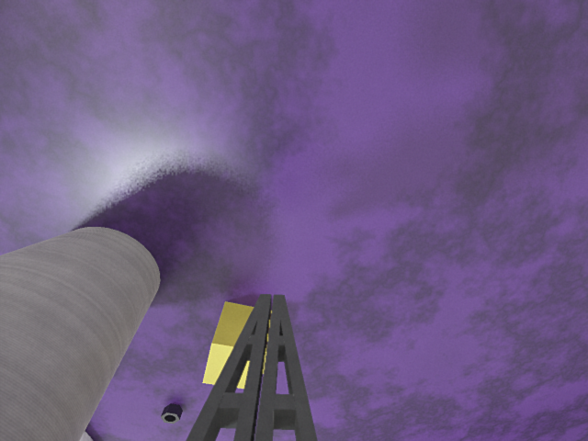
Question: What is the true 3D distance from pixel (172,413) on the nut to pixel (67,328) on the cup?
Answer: ~0.157 m

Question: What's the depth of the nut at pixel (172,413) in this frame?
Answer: ~0.185 m

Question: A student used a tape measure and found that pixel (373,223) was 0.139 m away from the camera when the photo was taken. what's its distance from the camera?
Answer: 0.139 m

